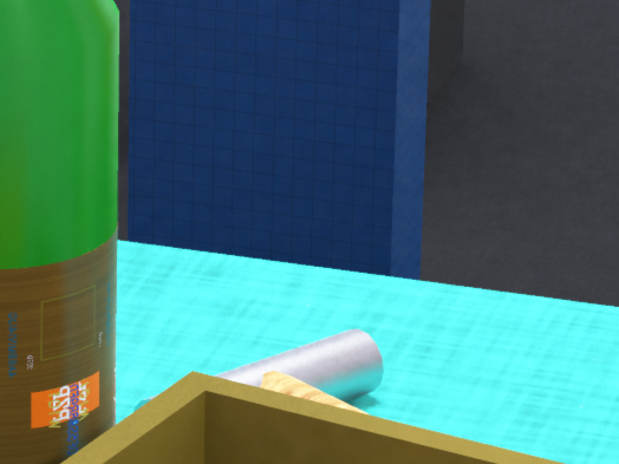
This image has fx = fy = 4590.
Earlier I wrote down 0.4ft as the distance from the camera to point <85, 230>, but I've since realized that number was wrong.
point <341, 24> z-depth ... 11.3ft.
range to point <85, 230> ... 5.2ft.
